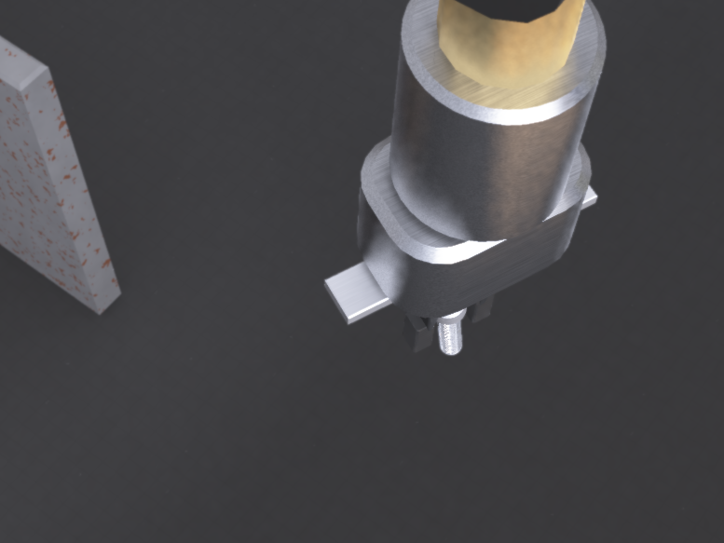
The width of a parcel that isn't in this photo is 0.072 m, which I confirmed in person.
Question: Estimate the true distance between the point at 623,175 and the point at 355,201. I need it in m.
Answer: about 0.317 m

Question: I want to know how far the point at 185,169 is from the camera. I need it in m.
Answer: about 1.79 m

